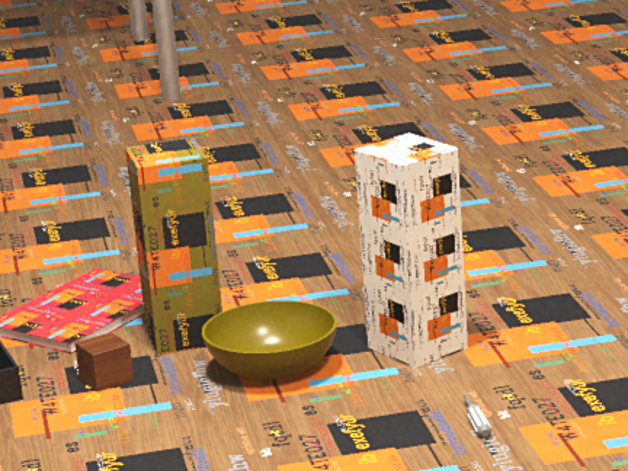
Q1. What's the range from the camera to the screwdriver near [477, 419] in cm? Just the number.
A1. 181

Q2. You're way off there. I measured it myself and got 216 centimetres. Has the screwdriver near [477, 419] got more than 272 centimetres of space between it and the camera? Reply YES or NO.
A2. NO

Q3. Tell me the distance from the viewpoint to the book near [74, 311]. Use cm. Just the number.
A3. 255

